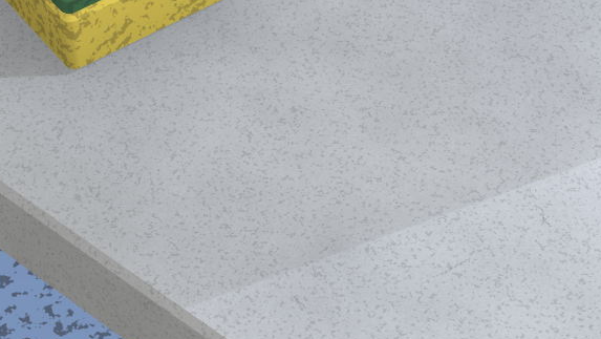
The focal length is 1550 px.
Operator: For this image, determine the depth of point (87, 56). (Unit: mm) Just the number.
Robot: 415
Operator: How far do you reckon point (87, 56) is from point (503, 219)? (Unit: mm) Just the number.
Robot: 119
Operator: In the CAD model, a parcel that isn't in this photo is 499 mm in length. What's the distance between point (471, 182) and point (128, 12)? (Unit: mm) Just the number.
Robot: 102
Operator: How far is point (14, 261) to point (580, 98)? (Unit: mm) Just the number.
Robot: 939
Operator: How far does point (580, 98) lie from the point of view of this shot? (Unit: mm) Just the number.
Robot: 418
